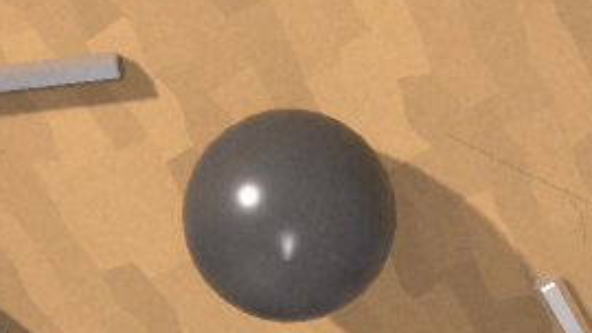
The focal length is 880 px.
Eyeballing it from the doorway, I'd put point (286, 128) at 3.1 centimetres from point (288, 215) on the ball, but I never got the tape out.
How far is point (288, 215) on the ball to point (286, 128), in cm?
2.4
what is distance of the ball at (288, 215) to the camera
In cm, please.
20.6
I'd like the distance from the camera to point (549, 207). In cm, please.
26.2
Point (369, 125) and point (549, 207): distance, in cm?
6
